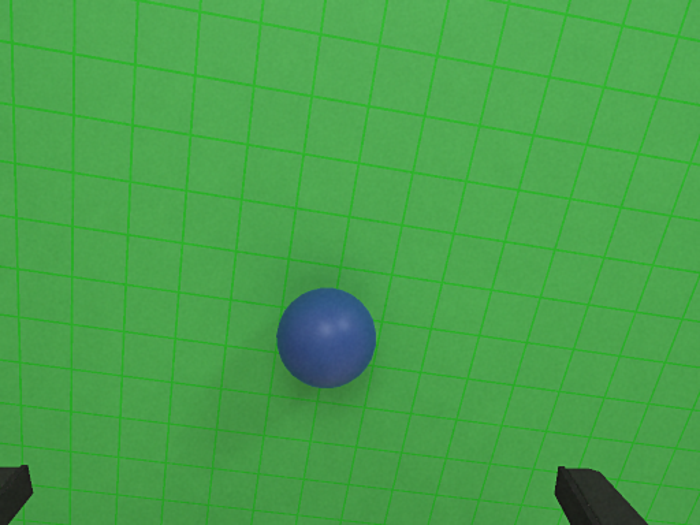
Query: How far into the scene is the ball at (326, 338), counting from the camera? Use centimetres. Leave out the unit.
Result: 19.2
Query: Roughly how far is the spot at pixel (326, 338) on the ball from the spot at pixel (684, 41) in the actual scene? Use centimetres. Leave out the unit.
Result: 17.5
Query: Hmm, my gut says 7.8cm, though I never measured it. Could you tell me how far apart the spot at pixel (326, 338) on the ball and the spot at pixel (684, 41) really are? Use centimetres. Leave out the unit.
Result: 17.5
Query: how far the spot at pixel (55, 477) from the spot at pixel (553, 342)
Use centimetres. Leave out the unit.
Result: 24.3
